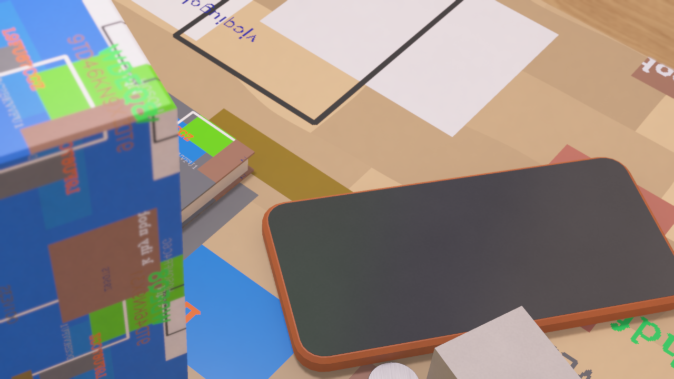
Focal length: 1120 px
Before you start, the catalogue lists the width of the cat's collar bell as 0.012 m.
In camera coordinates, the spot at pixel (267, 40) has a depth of 0.48 m.
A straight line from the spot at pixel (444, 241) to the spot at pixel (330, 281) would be 0.05 m long.
